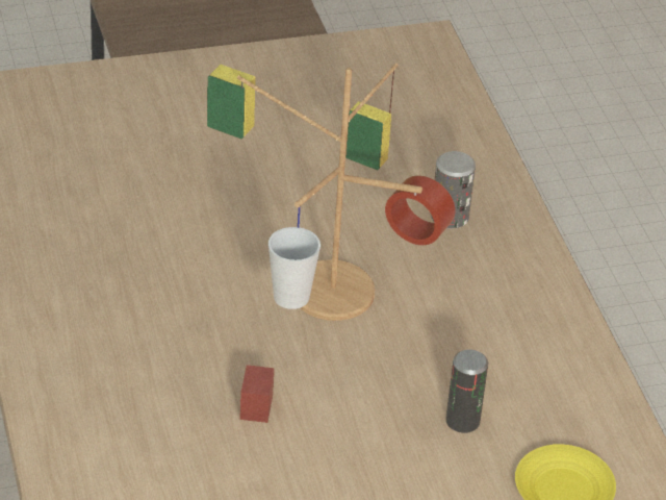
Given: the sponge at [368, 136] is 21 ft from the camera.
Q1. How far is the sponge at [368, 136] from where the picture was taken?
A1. 21 ft

